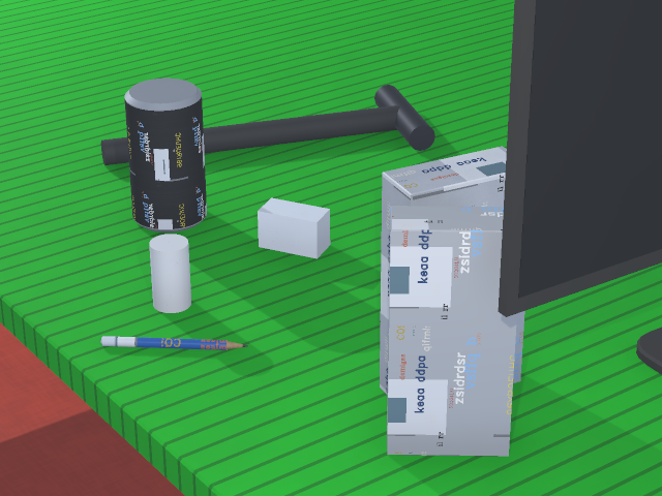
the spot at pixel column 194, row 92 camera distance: 53.3 inches
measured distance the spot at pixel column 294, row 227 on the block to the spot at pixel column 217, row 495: 13.5 inches
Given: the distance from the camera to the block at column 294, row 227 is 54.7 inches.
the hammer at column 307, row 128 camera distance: 63.1 inches
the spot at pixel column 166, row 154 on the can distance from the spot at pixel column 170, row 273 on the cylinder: 5.9 inches
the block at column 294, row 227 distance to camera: 54.7 inches
